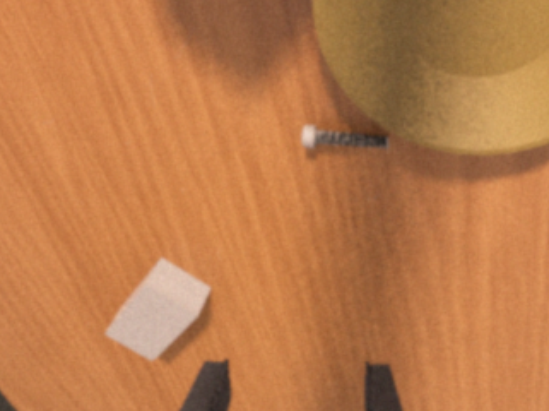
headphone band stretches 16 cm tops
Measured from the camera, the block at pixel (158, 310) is 41 cm away.
